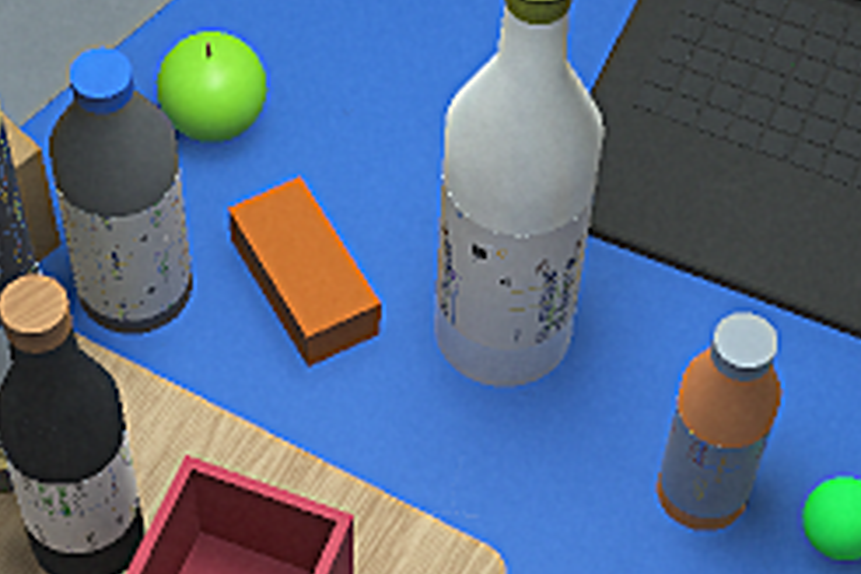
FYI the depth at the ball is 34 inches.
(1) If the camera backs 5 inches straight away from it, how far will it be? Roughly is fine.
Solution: 39 inches
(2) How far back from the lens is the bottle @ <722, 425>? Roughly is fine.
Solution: 32 inches
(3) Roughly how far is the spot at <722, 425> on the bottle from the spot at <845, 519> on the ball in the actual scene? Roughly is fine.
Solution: 3 inches
